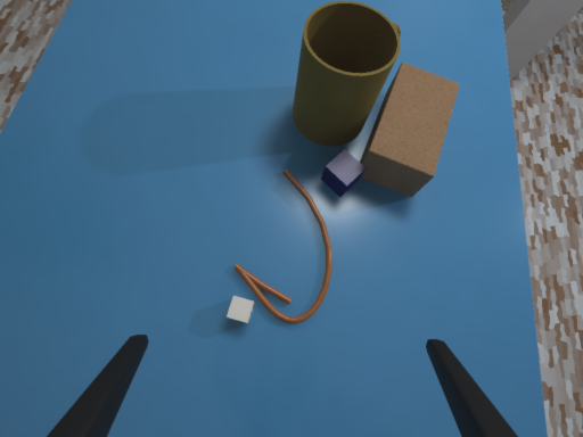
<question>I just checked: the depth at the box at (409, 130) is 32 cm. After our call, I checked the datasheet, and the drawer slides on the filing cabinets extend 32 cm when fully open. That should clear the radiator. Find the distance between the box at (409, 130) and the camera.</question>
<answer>32 cm</answer>
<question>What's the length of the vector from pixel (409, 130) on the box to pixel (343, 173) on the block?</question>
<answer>roughly 7.7 cm</answer>
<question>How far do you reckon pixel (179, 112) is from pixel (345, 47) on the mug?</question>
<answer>roughly 19 cm</answer>
